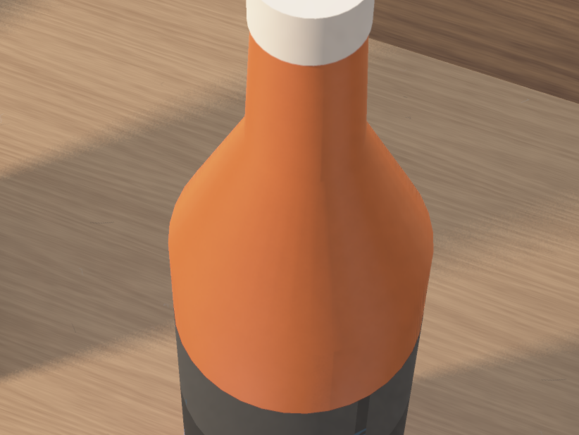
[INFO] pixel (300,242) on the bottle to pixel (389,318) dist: 41 mm
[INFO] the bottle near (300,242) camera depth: 437 mm
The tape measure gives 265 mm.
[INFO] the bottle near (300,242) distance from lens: 265 mm
